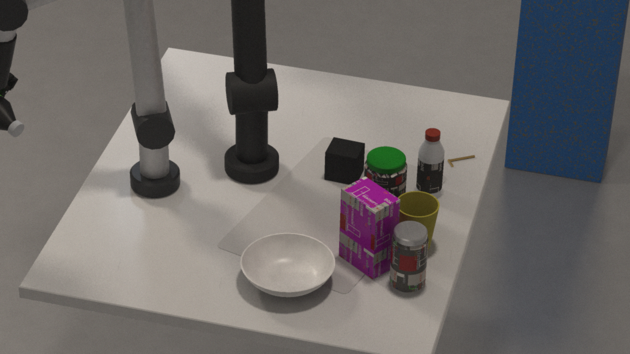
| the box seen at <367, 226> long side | 0.6 ft |
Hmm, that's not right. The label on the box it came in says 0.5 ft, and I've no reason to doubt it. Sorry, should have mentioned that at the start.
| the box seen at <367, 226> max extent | 0.5 ft |
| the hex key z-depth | 10 ft |
